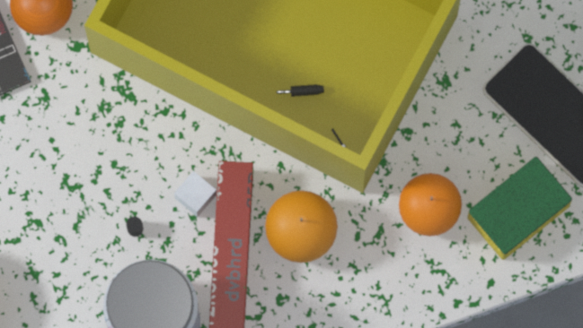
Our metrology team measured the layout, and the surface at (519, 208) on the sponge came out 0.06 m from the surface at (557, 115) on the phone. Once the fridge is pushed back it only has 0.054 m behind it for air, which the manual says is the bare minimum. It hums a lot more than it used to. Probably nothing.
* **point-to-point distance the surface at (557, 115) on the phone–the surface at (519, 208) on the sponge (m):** 0.06
